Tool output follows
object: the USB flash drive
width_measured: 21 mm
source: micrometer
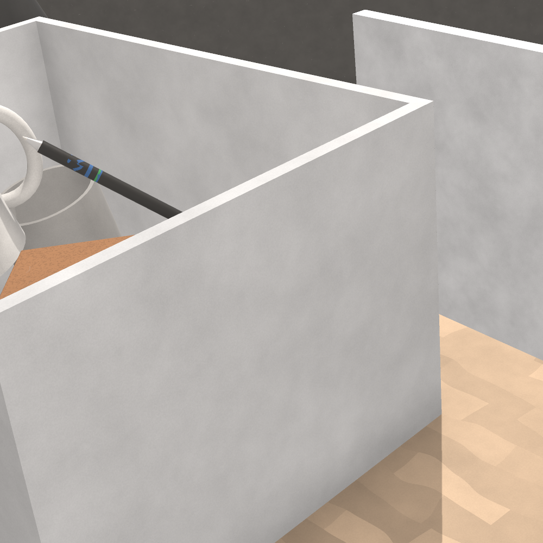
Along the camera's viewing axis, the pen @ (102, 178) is 675 mm out.
